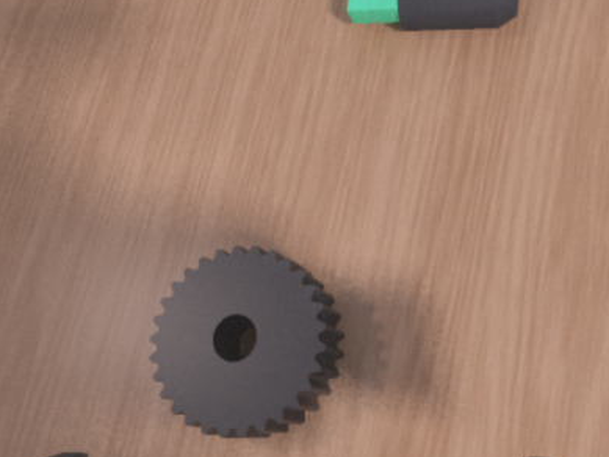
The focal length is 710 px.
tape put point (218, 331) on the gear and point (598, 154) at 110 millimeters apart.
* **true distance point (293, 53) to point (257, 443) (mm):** 116
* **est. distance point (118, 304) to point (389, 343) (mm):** 84
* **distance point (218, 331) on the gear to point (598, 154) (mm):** 110
